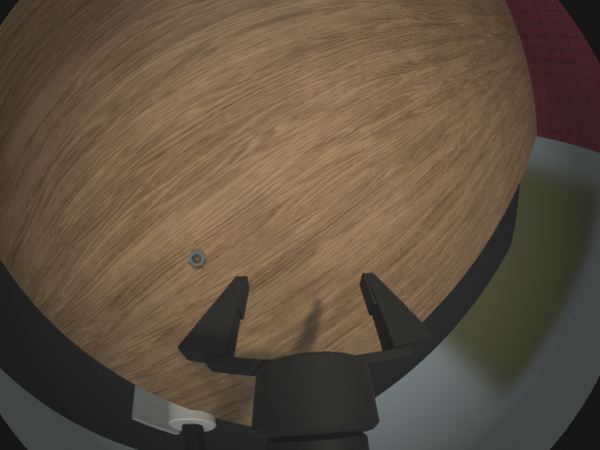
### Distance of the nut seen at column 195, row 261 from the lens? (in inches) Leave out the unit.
6.5

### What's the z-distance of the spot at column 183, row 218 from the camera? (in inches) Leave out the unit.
6

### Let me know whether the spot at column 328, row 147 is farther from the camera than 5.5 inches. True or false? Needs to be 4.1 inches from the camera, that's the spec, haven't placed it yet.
true

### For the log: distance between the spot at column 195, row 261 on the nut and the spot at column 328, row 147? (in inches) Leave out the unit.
5.9

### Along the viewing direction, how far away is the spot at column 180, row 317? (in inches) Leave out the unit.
7.1

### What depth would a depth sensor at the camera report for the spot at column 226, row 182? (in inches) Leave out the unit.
6.2

